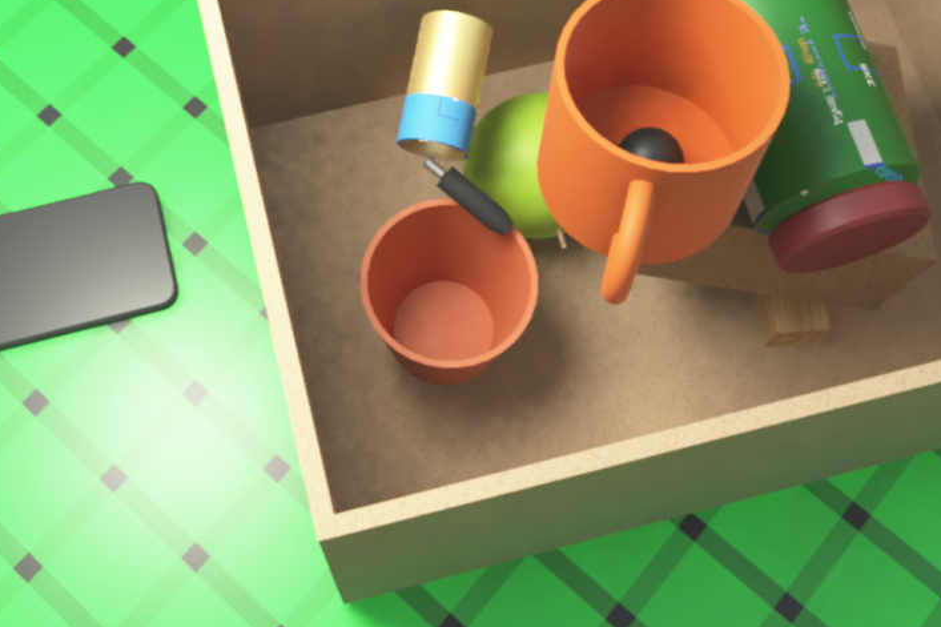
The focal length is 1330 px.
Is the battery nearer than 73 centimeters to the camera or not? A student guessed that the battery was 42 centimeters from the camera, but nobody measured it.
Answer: yes
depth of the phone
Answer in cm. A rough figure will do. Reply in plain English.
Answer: The phone has a depth from the camera of 69 centimeters.
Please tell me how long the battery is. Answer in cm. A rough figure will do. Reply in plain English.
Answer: The longest visible dimension of the battery is 7 centimeters.
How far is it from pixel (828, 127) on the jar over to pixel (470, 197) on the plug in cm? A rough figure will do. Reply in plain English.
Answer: The 3D distance between pixel (828, 127) on the jar and pixel (470, 197) on the plug comes to 16 centimeters.
